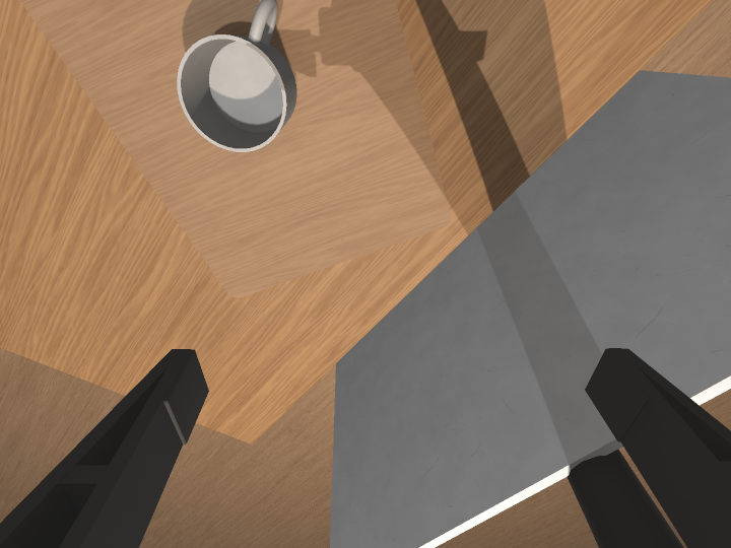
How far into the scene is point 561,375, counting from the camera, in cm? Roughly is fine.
49 cm
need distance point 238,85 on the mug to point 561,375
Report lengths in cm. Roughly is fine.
53 cm
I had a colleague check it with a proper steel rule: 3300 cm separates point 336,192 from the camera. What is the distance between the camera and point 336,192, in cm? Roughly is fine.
I think there's been a mix-up: it looks like 44 cm, not 3300 cm.
